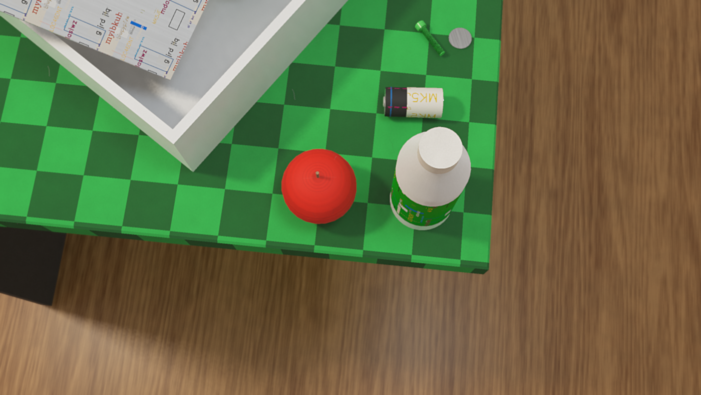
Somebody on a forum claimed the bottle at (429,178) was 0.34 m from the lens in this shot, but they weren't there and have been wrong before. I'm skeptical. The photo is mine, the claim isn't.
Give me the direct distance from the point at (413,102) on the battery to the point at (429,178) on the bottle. approx. 0.132 m
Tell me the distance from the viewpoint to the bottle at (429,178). approx. 0.525 m
